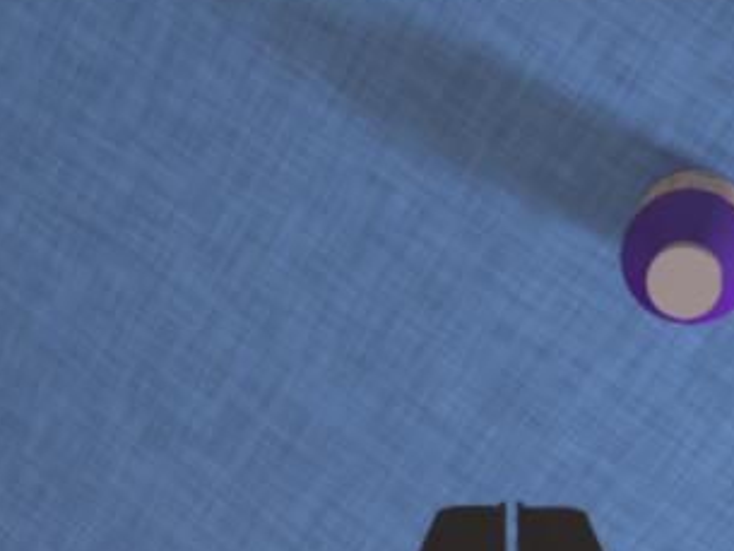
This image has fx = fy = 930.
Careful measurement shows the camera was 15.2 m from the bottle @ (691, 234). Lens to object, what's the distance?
15.2 m can't be right. It looks like about 15.2 inches.

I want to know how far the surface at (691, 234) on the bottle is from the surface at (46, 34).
18.3 inches

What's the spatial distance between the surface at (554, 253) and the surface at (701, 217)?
6.5 inches

